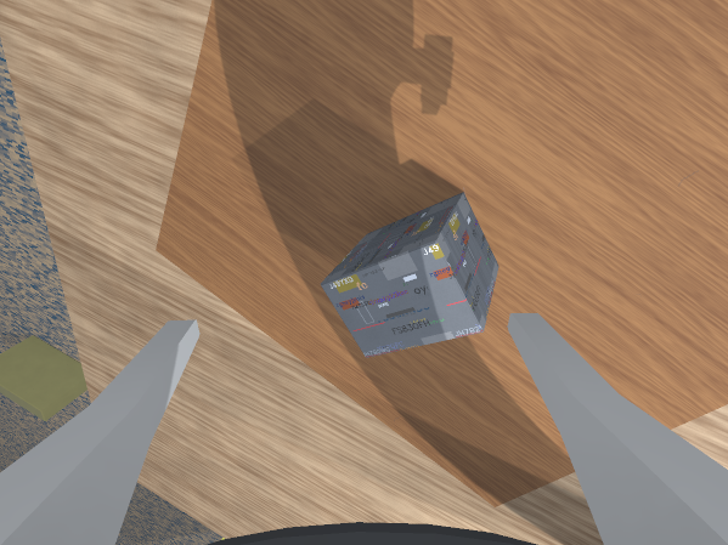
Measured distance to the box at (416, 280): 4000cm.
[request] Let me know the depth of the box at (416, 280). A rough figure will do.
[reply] It looks closer to 19cm, so I'd double-check that 4000cm.
